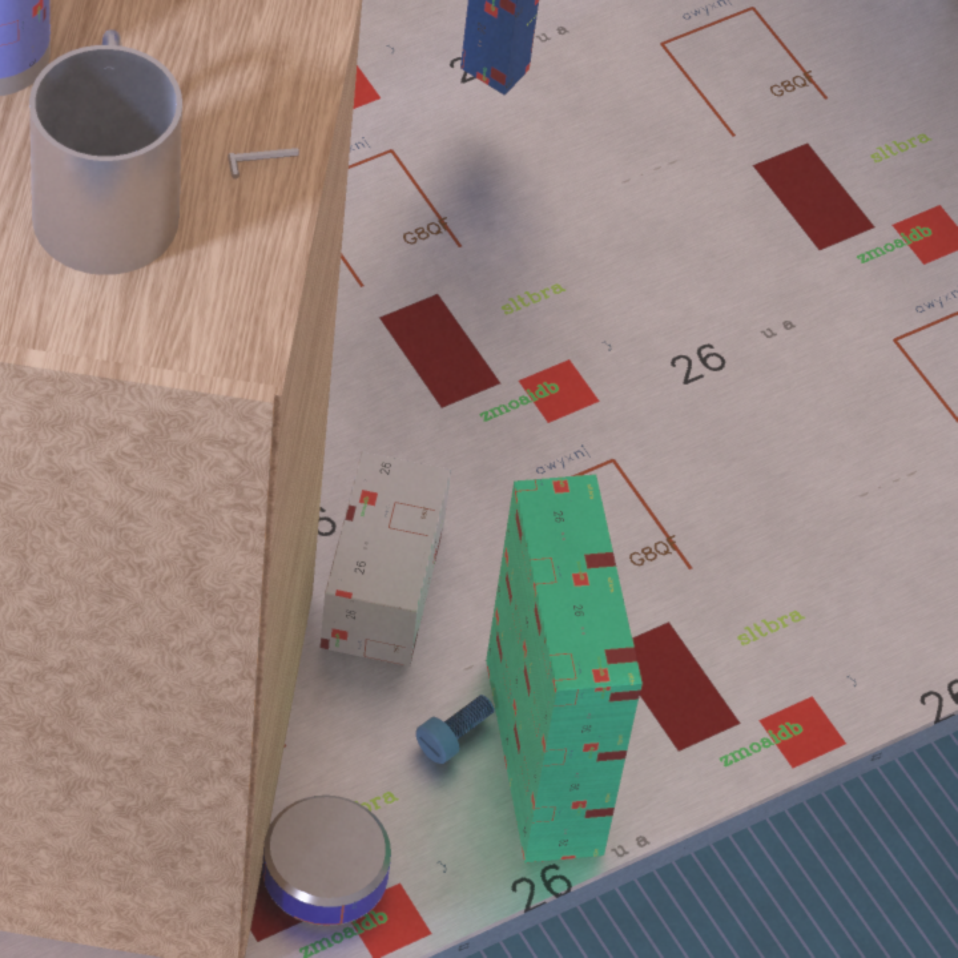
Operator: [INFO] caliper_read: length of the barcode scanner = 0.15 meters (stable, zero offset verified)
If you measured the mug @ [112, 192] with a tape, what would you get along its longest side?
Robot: approximately 0.13 meters
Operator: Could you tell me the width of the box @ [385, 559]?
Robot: approximately 0.07 meters
